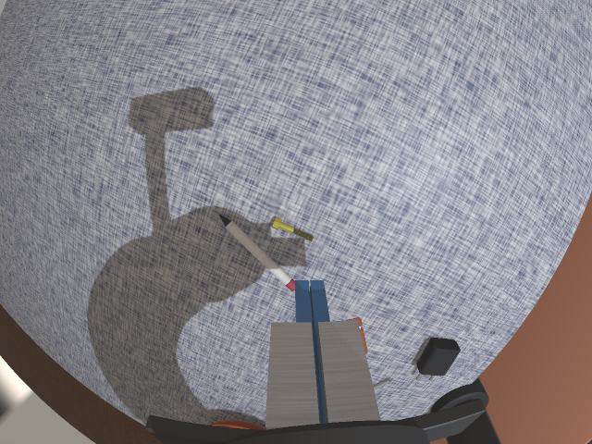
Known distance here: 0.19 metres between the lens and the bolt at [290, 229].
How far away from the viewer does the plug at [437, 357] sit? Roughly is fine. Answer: Approximately 0.19 metres
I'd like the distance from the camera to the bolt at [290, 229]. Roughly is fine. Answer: 0.19 metres
